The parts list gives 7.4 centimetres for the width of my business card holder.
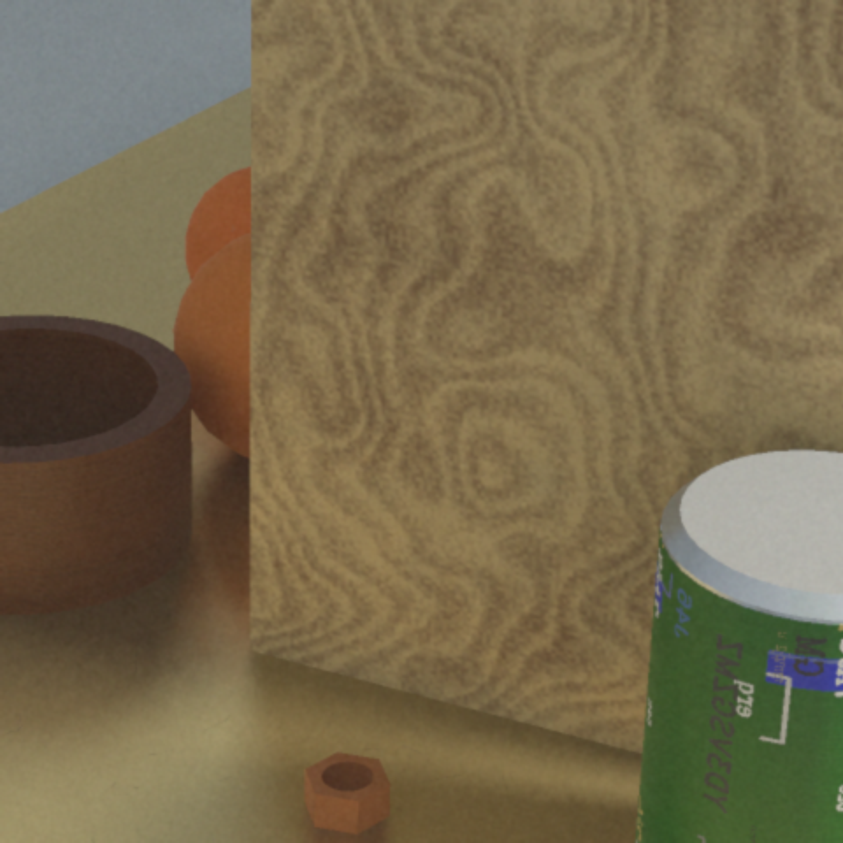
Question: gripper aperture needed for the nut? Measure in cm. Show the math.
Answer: Depth ~ 68.7 cm
Edge pixels: (306, 792), (389, 792)
Apparent size = 389 - 306 = 83 px
Focal length ~ 2760 px
True size = depth * apparent size / focal length = 68.7 * 83 / 2760 = 2.1 cm
